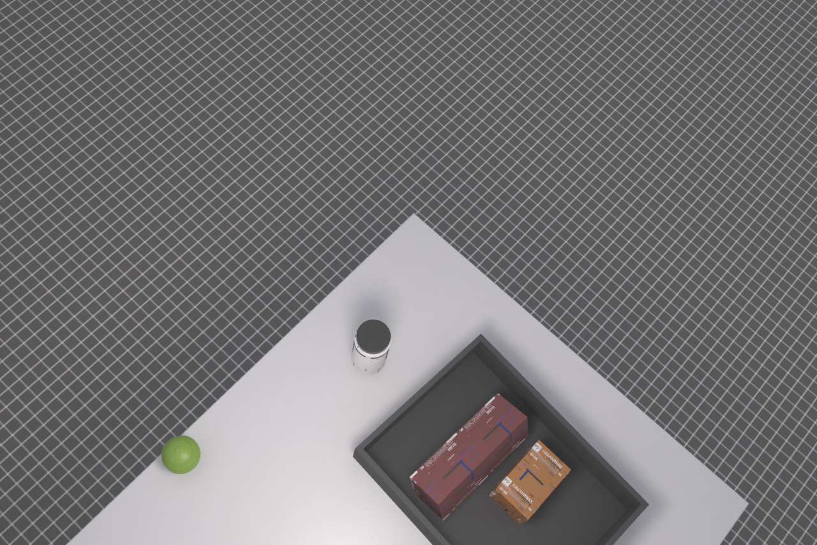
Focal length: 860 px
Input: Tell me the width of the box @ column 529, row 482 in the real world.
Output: 0.07 metres
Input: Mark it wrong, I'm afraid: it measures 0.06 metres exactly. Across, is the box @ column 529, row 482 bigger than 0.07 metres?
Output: no
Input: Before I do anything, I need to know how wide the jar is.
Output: 0.05 metres
